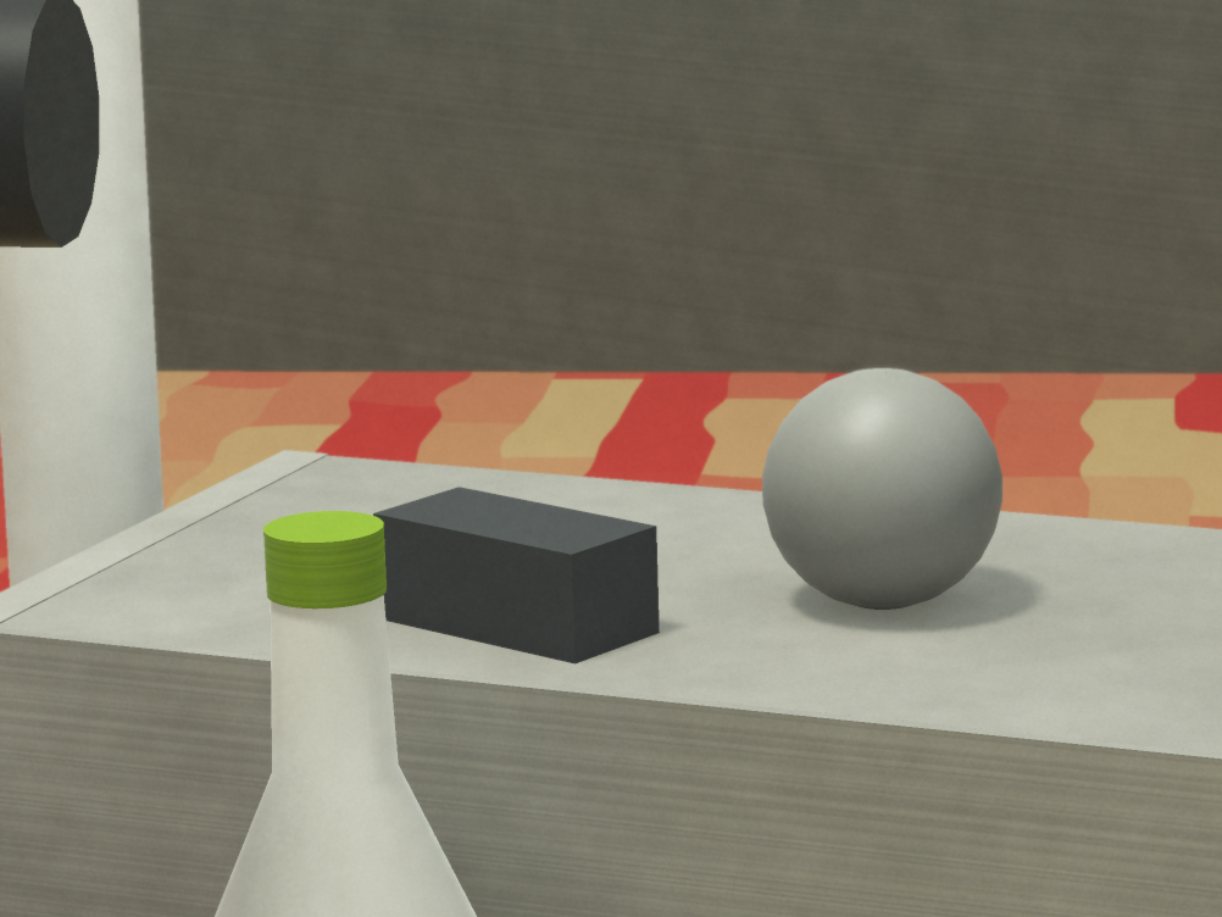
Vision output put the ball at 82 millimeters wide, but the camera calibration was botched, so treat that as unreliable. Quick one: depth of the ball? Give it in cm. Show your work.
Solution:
Actual size ≈ 6.5 cm
Edges: (762, 488), (1001, 488)
Size in the image = 1001 − 762 = 239 px
Focal length ≈ 4160 px
Distance from the camera = focal length × actual size ÷ size in the image = 4160 × 6.5 ÷ 239 = 113.1 cm
